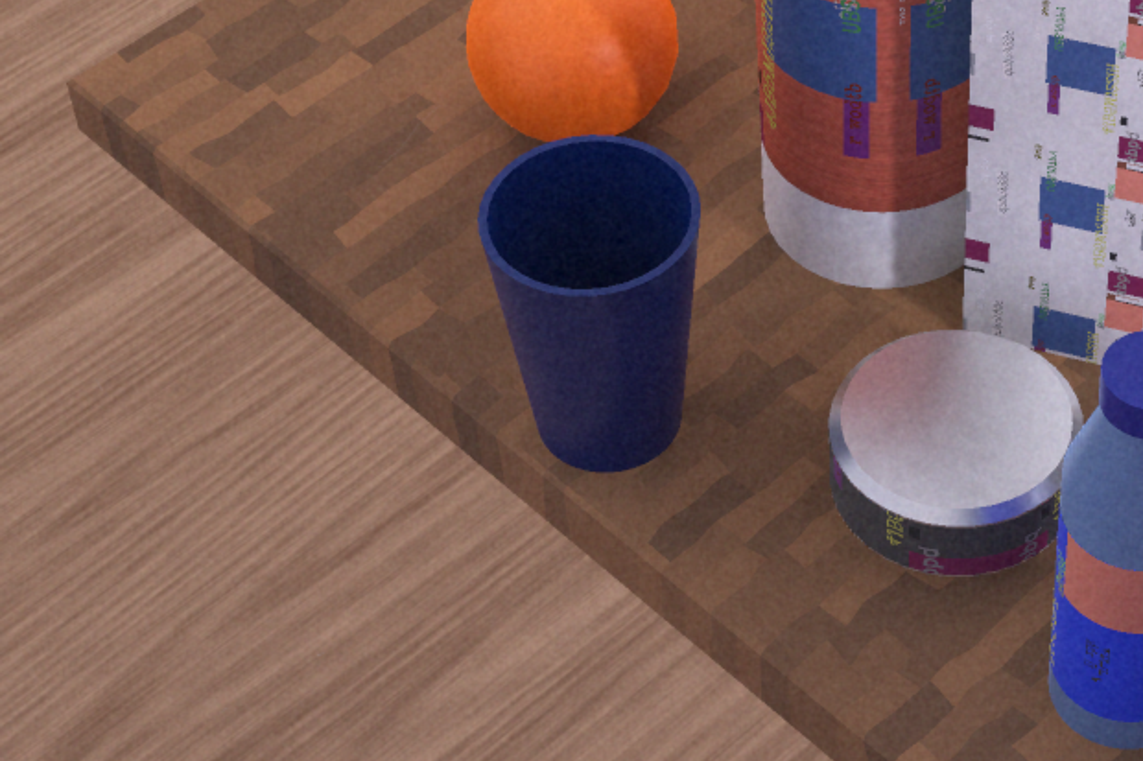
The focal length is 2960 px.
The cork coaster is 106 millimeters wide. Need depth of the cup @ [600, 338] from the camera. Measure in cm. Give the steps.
Real span: about 6.4 cm
Edge pixels: (498, 294), (689, 311)
Apparent span = sqrt((689 - 498)^2 + (311 - 294)^2) = 192 px
Distance = focal length * real span / apparent span = 2960 * 6.4 / 192 = 98.7 cm
